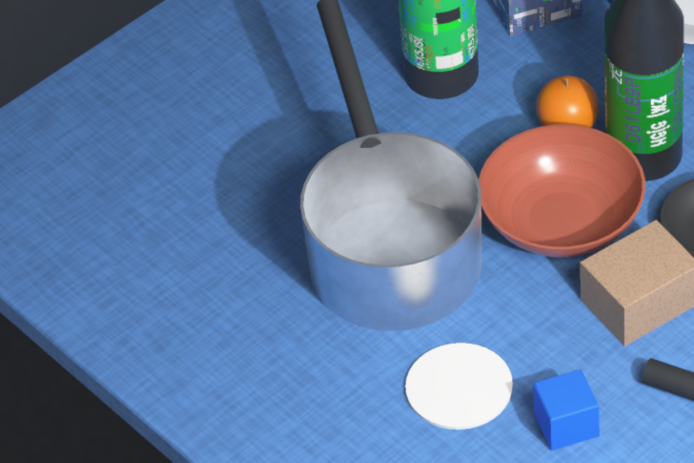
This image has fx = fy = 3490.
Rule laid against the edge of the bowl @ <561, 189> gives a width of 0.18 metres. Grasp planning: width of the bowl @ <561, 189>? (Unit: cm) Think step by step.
Physical span = 18.0 cm (given)
So the width is 18.0 cm.
